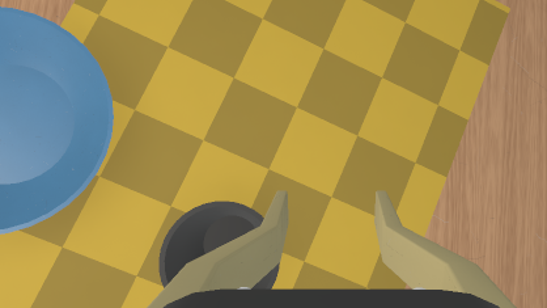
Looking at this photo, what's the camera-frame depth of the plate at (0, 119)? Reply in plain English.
In camera coordinates, the plate at (0, 119) has a depth of 29.9 centimeters.
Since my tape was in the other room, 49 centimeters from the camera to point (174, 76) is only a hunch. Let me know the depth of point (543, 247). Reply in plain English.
Point (543, 247) sits 30.3 centimeters from the camera.
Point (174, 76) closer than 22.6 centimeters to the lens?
no
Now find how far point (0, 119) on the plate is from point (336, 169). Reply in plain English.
Point (0, 119) on the plate and point (336, 169) are 24.5 centimeters apart.
